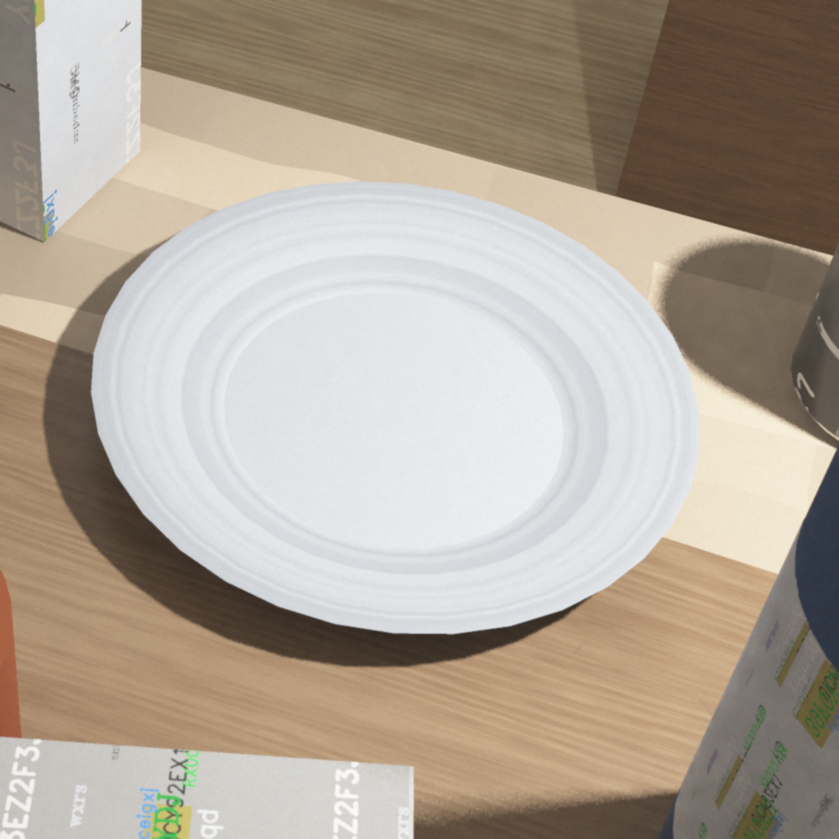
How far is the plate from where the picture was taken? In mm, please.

610 mm

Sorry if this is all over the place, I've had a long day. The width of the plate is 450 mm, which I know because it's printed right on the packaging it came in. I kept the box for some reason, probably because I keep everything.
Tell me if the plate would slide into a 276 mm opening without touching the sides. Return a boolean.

False

